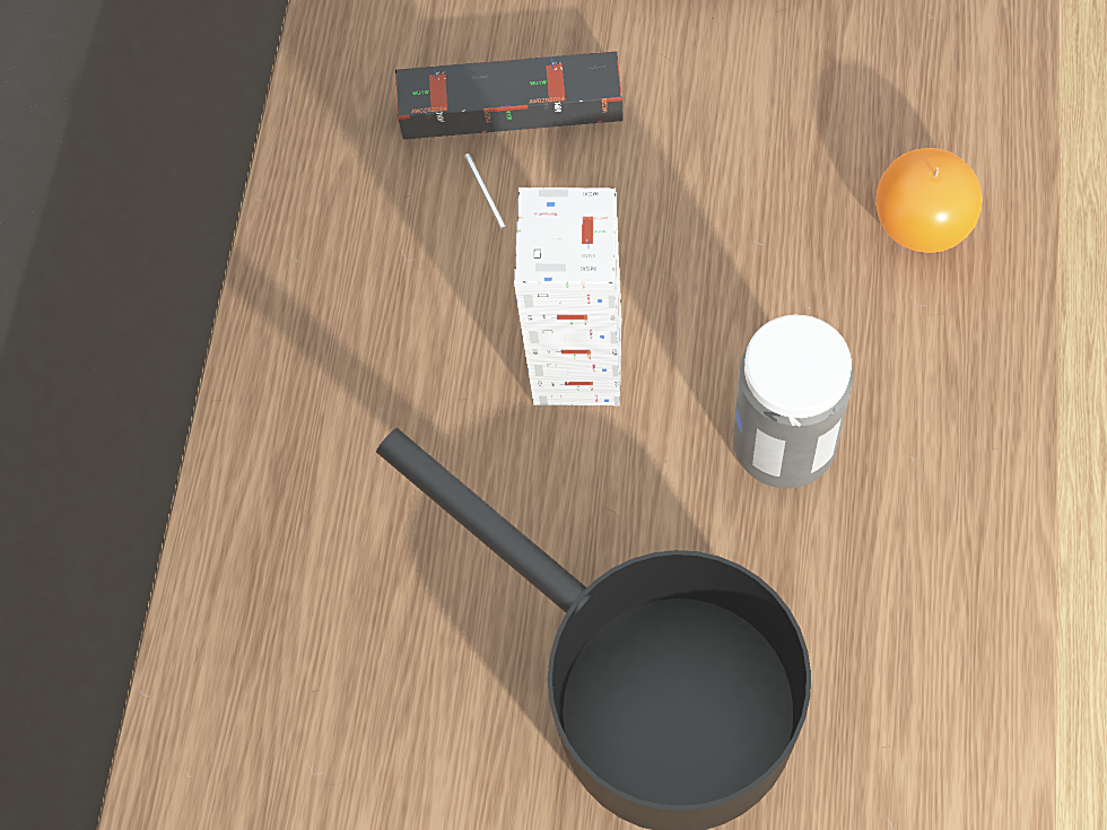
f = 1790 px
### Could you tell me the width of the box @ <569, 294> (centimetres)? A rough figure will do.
7

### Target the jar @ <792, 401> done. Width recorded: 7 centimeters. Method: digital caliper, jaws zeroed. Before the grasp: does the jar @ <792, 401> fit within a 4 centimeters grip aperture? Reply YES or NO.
NO

